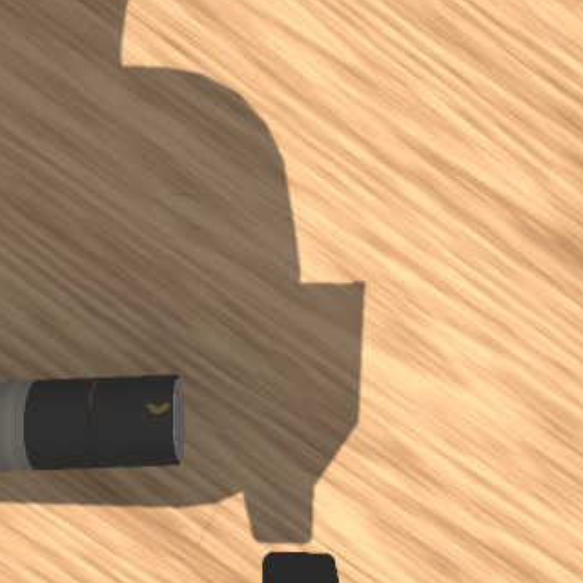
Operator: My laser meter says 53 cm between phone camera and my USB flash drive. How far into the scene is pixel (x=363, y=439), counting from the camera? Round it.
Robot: About 13 cm
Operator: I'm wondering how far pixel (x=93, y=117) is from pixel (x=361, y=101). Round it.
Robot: About 4 cm
